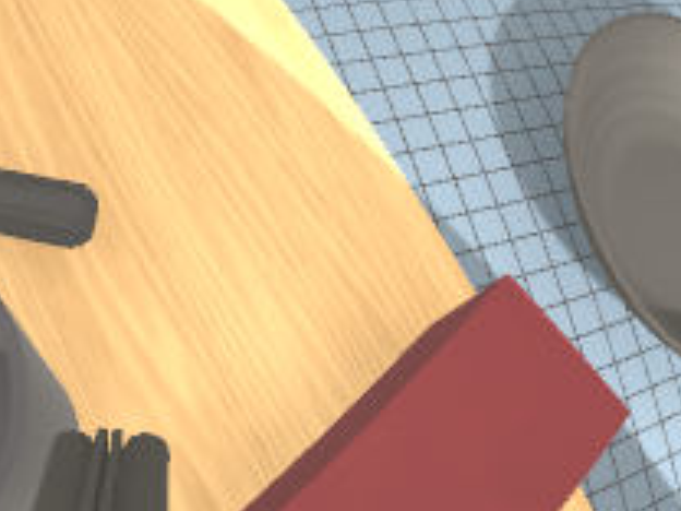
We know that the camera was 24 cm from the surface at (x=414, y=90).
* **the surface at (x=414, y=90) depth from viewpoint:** 24 cm
